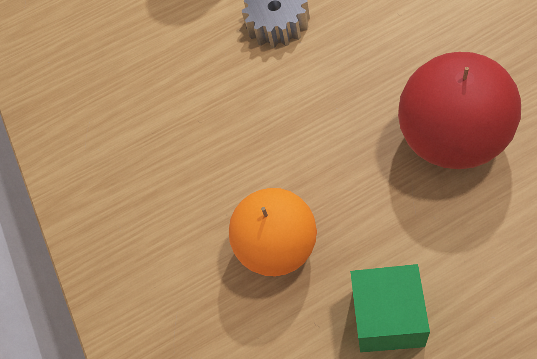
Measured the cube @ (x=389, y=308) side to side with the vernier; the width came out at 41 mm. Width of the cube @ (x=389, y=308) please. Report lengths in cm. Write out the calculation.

True span = 4.1 cm (from the question)
No estimate is needed, so the answer is 4.1 cm.
